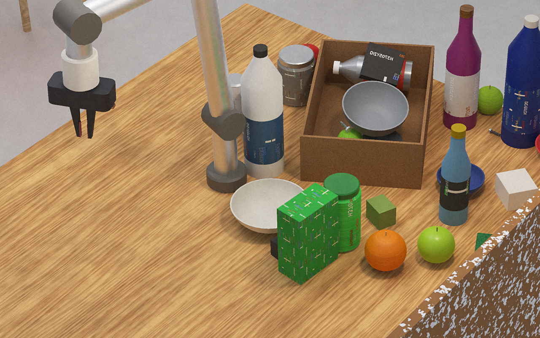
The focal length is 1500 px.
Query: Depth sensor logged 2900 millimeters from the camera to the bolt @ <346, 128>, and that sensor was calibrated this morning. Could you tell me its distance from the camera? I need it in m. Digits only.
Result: 2.9
